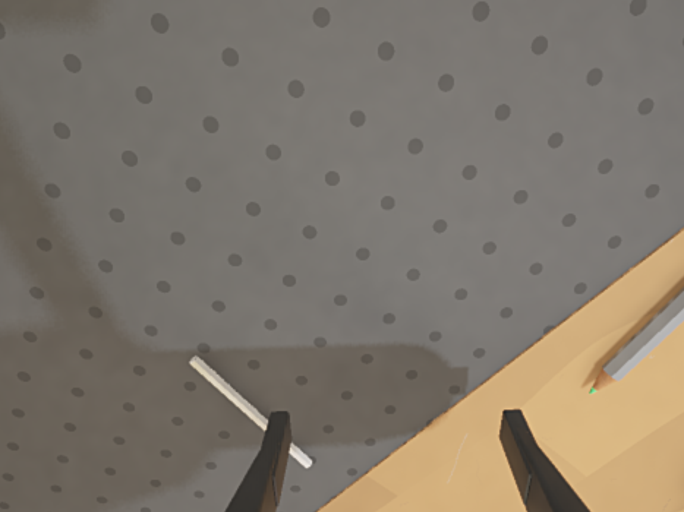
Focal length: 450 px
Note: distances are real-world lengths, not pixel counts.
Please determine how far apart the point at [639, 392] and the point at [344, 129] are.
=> Roughly 0.166m in a straight line.
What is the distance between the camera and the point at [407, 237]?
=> The camera is 0.161m from the point at [407, 237].
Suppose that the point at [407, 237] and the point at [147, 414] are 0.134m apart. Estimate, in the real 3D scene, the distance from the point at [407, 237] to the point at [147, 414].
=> That's given as 0.134m.
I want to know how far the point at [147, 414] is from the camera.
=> It's 0.192m away.
